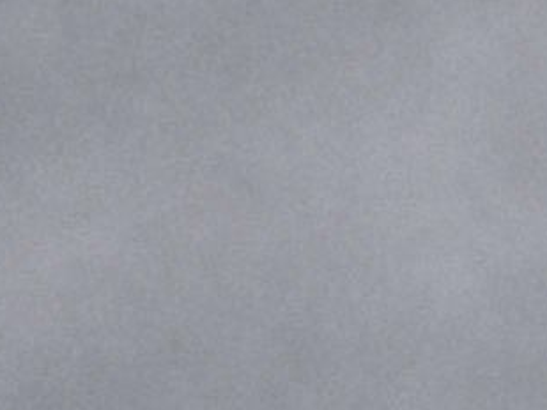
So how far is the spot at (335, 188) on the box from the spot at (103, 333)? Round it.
about 6 cm
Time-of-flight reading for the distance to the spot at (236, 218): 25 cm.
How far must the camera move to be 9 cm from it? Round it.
16 cm
